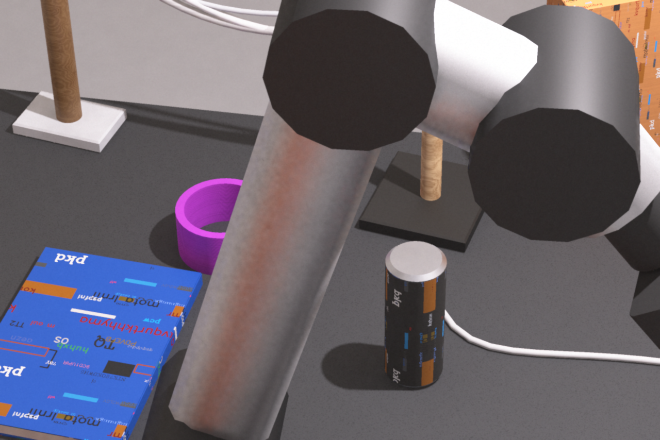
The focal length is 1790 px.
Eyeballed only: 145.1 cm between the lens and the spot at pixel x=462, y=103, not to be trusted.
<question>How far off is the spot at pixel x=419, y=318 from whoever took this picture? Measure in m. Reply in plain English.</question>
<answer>Depth: 1.547m.</answer>
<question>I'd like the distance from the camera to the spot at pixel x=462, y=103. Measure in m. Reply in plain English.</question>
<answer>The spot at pixel x=462, y=103 sits about 1.129m away.</answer>
